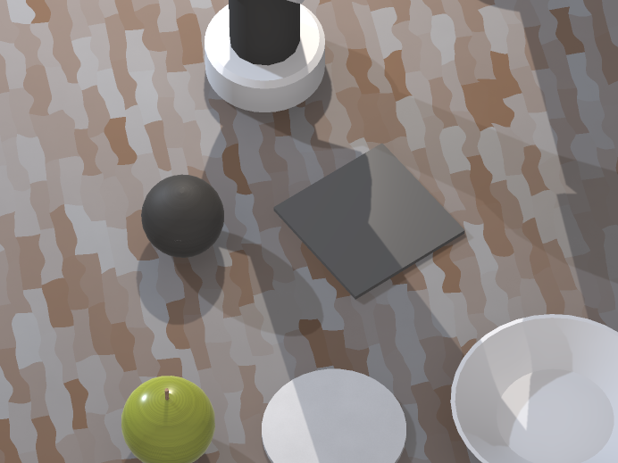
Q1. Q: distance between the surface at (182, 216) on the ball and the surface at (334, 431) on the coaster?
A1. around 0.6 feet

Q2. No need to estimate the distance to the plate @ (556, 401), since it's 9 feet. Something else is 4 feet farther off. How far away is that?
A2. 13 feet

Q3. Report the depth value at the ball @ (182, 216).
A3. around 9.1 feet

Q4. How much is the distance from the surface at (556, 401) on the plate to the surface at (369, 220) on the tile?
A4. around 0.6 feet

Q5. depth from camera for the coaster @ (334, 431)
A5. around 9 feet

